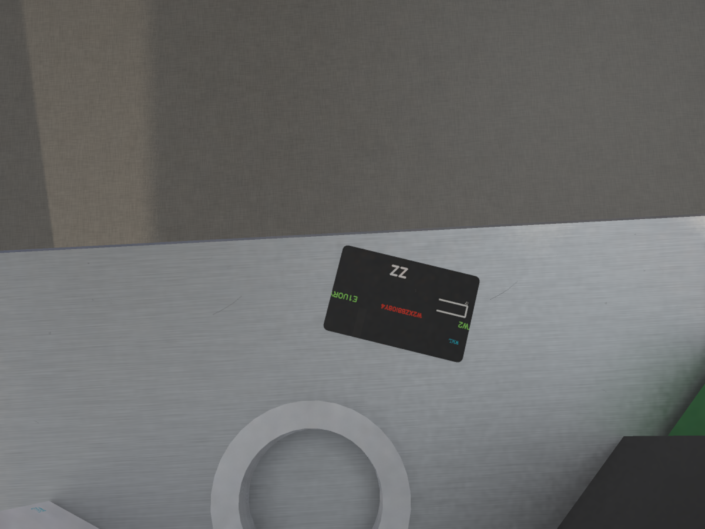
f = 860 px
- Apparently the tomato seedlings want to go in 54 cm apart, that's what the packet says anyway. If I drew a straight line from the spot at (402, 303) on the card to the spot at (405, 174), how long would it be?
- ~97.4 cm
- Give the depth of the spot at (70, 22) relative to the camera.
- ~152.9 cm
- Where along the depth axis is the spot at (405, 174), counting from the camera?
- ~147.4 cm
